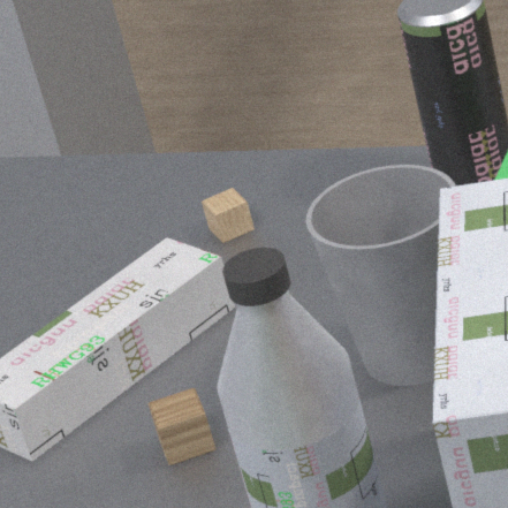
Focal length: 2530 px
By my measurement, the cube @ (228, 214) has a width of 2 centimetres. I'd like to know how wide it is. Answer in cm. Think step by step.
True size = 2.0 cm (from the question)
So the width is 2.0 cm.
